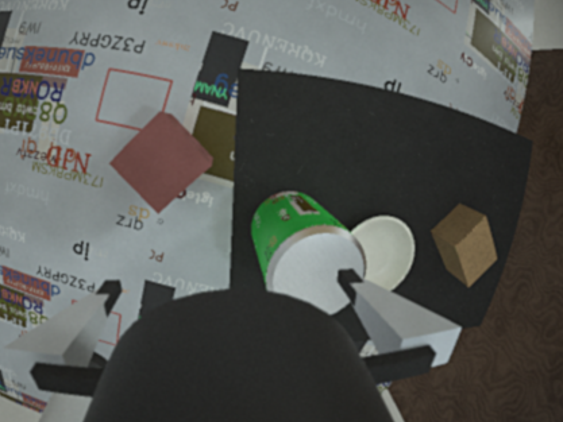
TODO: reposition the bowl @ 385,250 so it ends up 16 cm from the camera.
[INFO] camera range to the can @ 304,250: 20 cm
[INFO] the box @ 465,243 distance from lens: 30 cm
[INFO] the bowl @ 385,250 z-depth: 33 cm
